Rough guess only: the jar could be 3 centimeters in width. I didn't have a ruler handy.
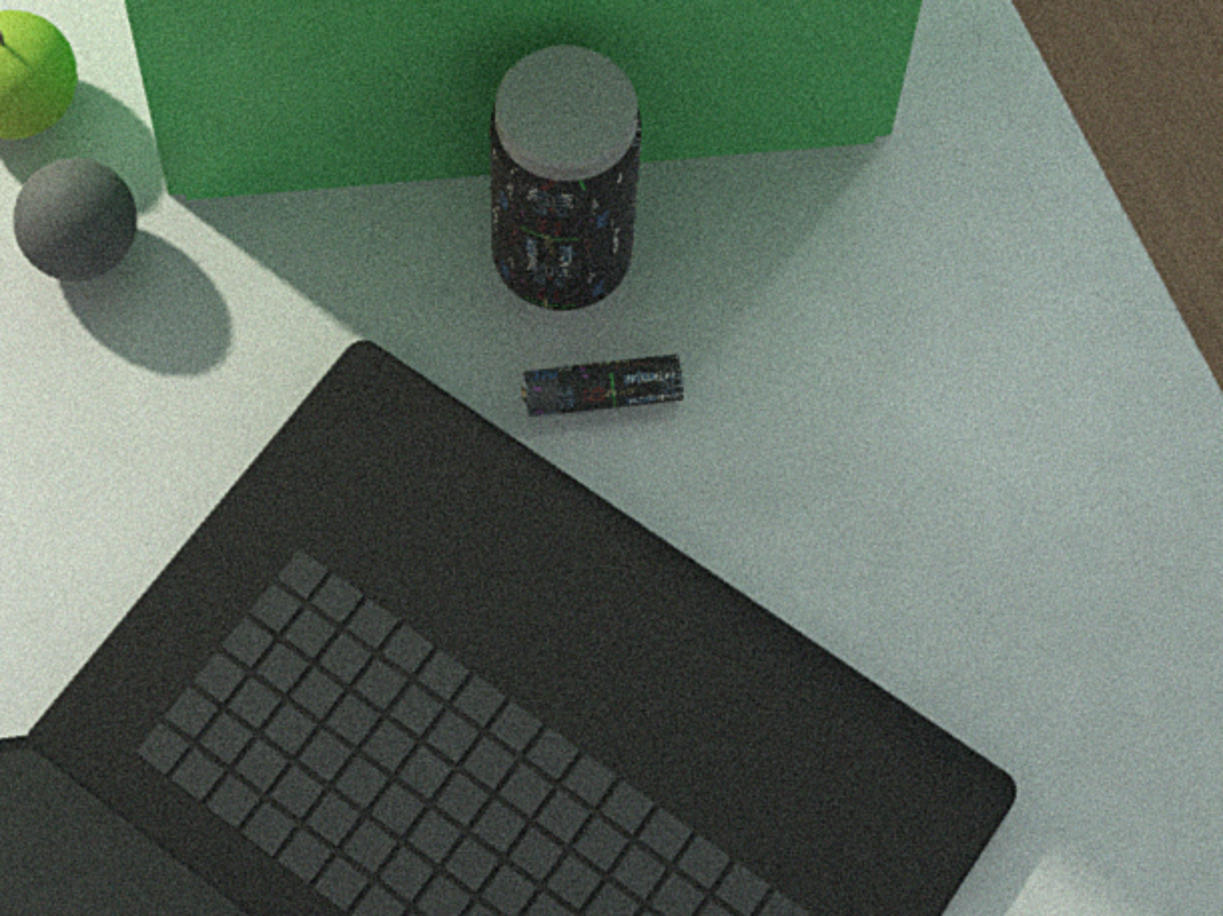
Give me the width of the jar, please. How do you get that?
Depth ~ 122.0 cm
Endpoints: (492, 177), (636, 177)
Size in the image = 636 - 492 = 144 px
Focal length ~ 2850 px
Actual size = depth * size in the image / focal length = 122.0 * 144 / 2850 = 6.2 cm
